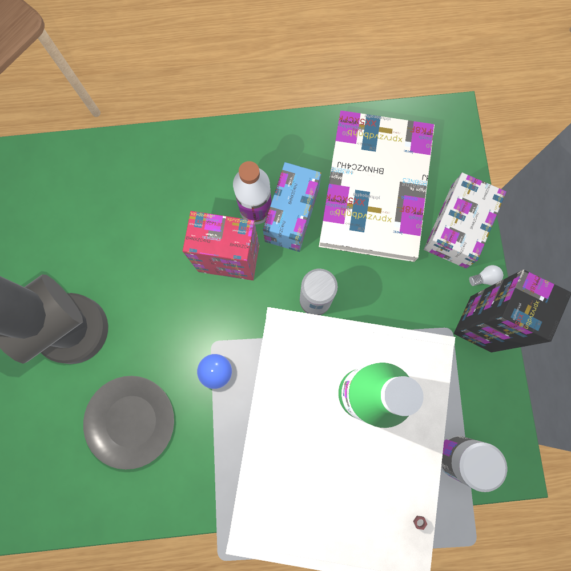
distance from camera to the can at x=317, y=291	31.1 inches
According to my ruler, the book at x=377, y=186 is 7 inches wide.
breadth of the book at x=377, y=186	7 inches
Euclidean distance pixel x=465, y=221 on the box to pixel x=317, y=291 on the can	12.1 inches
